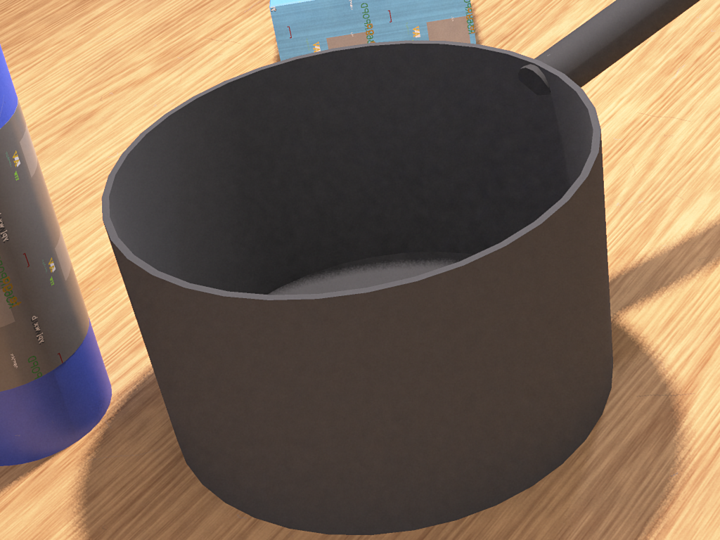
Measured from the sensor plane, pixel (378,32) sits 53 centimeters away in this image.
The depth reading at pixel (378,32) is 53 centimeters.
